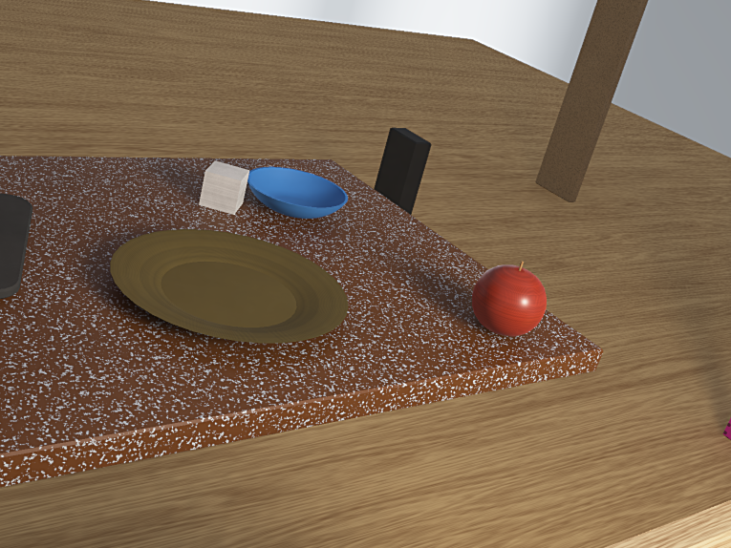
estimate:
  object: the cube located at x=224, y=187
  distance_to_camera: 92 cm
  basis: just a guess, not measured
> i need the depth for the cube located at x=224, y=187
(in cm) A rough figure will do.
114
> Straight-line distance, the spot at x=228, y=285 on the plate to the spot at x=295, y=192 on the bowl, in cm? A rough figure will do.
31
